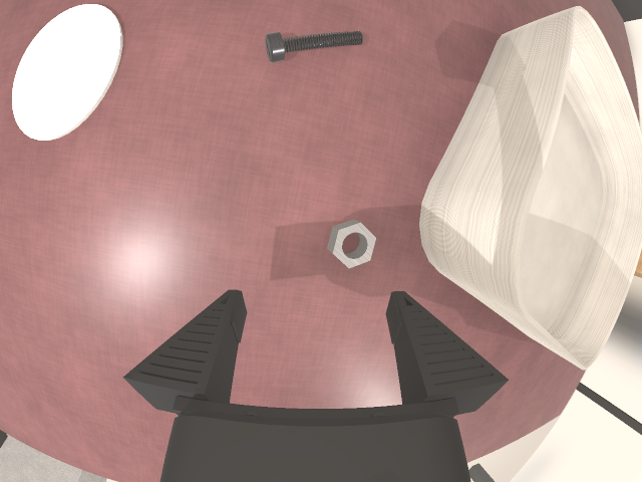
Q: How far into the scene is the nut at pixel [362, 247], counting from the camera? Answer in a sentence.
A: In camera coordinates, the nut at pixel [362, 247] has a depth of 0.181 m.
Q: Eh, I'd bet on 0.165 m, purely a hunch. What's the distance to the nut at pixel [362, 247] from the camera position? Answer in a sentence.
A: The depth of the nut at pixel [362, 247] is 0.181 m.
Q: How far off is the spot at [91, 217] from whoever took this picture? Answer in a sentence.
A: The depth at the spot at [91, 217] is 0.14 m.
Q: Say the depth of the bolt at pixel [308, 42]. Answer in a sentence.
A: Measured from the camera, the bolt at pixel [308, 42] is 0.139 m away.
